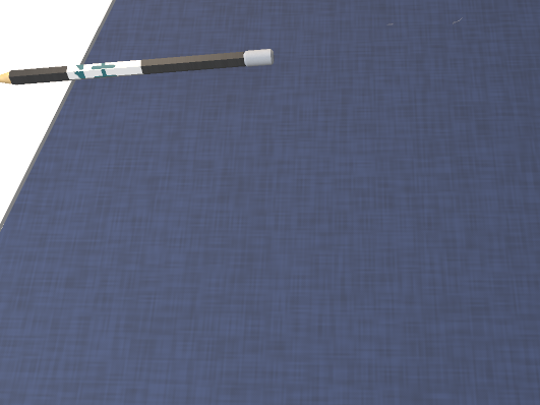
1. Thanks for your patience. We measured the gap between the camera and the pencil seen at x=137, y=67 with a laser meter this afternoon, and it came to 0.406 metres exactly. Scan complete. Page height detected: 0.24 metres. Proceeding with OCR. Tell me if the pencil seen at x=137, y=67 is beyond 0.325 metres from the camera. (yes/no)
yes
